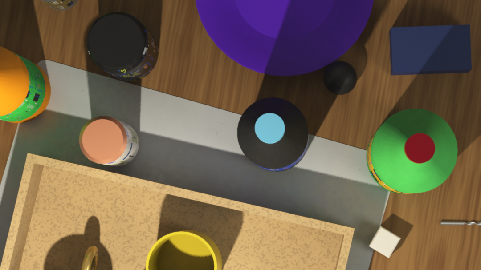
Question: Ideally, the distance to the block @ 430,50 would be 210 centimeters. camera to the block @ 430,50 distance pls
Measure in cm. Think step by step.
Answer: Real size ~ 5.5 cm
Edges: (429, 25), (431, 73)
Apparent size = sqrt((431 - 429)**2 + (73 - 25)**2) = 48 px
Focal length ~ 1690 px
Depth = focal length * real size / apparent size = 1690 * 5.5 / 48 = 193.6 cm
